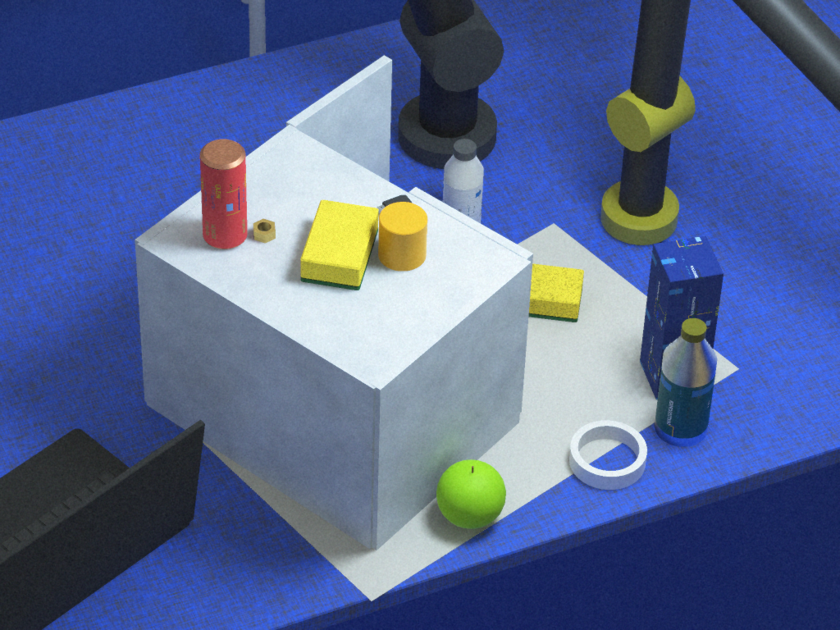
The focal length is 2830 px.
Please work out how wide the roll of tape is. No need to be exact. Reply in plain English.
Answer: The physical width of the roll of tape comes out to 0.1 meters.
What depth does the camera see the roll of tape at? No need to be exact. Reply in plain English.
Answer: The range from the camera to the roll of tape is 3.5 meters.
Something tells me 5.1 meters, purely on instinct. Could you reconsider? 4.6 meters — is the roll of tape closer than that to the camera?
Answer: yes
